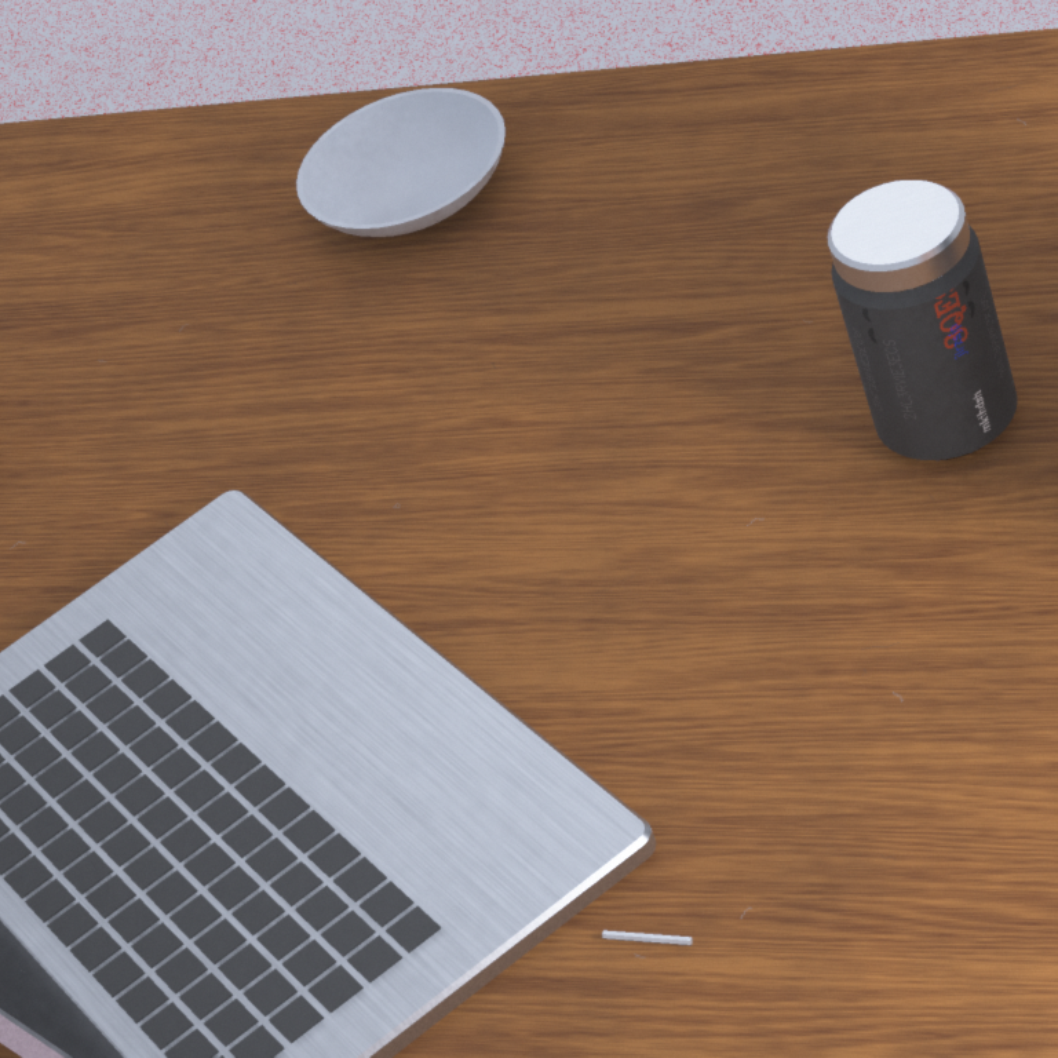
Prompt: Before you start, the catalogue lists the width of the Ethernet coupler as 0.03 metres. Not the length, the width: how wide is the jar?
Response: I'd say 0.06 metres.

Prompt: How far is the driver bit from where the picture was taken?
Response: About 1.27 metres from the camera.

